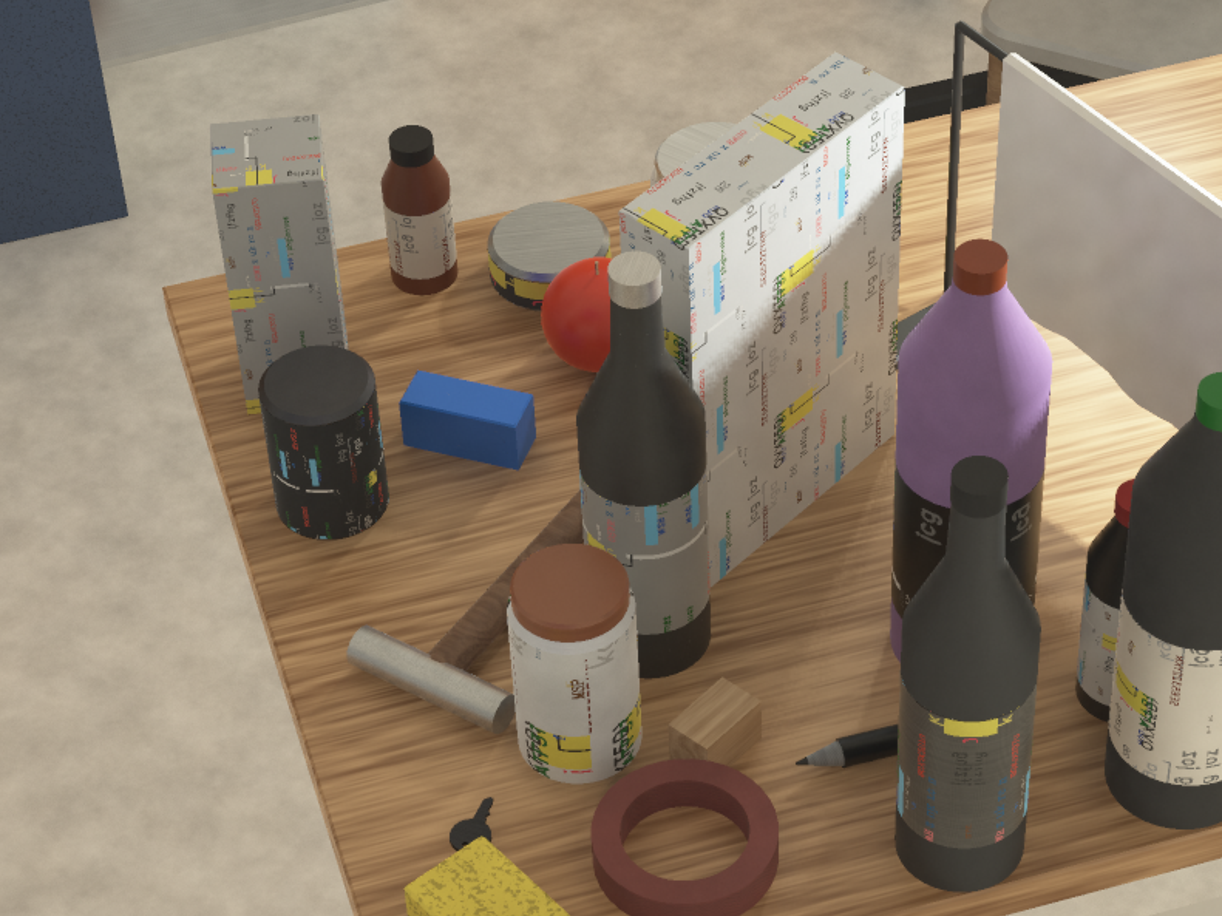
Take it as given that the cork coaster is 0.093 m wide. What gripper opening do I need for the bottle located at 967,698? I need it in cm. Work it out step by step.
Distance from the camera: about 183.8 cm
Endpoints: (901, 669), (1036, 678)
Span in the image = sqrt((1036 - 901)^2 + (678 - 669)^2) = 135 px
Focal length: about 3350 px
Actual span = distance from the camera * span in the image / focal length = 183.8 * 135 / 3350 = 7.4 cm
